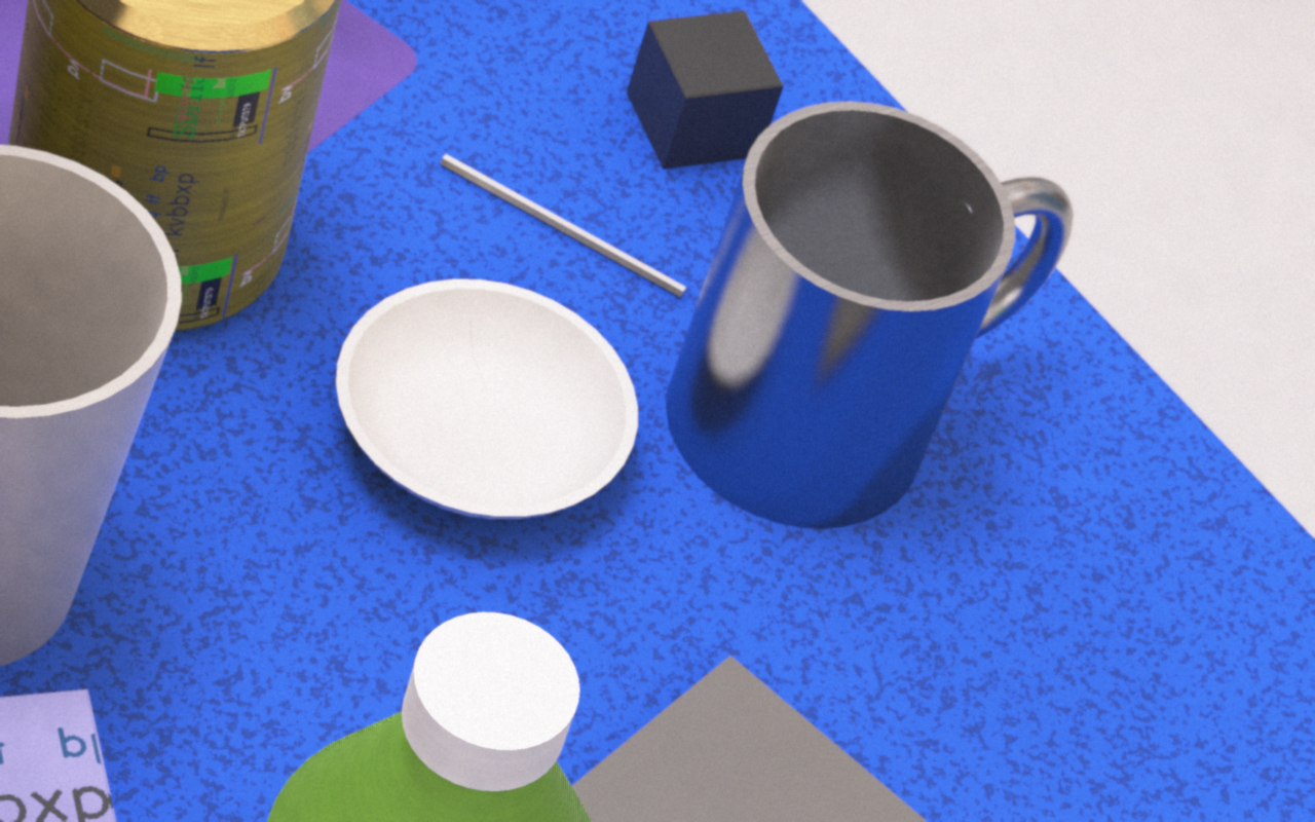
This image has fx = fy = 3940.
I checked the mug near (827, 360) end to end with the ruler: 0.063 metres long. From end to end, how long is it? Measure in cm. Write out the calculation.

Actual size ~ 6.3 cm (given)
There's nothing to calculate: the length is 6.3 cm.
